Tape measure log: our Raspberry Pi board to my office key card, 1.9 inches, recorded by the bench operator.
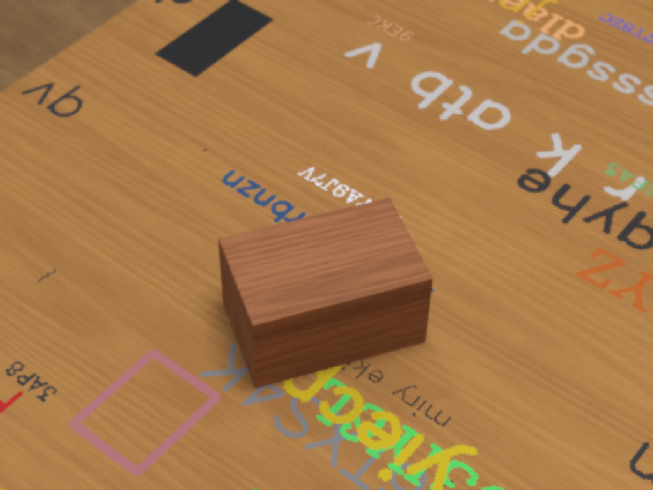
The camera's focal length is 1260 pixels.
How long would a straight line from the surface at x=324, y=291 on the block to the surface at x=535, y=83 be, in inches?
roughly 5.6 inches
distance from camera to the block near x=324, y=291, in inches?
13.2 inches or so.
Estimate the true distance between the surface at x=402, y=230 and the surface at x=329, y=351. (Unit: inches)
The distance is about 1.5 inches.
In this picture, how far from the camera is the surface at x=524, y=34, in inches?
Estimated at 17.9 inches.
